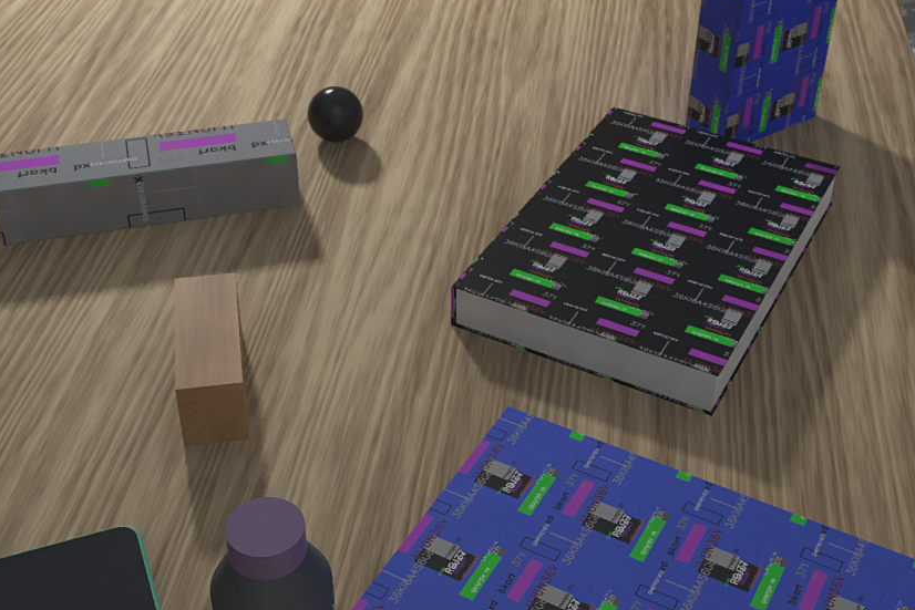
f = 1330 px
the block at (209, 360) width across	3.4 cm
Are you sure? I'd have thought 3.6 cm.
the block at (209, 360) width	3.4 cm
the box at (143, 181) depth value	82.3 cm
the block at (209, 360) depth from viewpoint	67.9 cm
